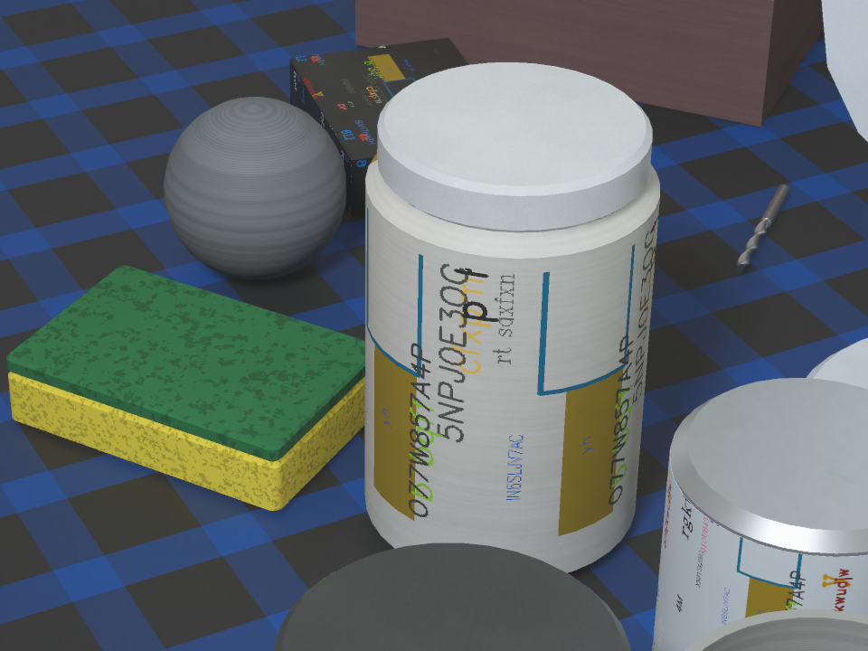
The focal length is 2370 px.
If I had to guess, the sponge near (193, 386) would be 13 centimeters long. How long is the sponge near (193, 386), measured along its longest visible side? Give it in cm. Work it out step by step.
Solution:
Distance from the camera ≈ 79.0 cm
Endpoints: (32, 335), (352, 436)
Apparent size = sqrt((352 - 32)^2 + (436 - 335)^2) = 336 px
True size = distance from the camera * apparent size / focal length = 79.0 * 336 / 2370 = 11.2 cm
